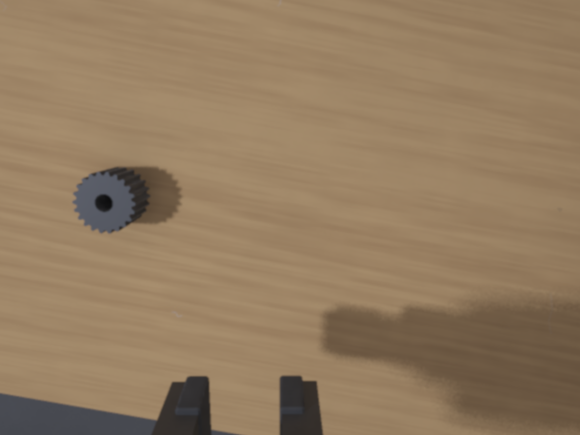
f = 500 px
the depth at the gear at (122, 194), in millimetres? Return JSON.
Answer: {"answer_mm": 157}
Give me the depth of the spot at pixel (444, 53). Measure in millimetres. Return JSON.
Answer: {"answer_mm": 164}
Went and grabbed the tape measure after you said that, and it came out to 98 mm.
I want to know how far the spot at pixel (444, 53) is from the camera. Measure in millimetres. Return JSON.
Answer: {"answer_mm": 98}
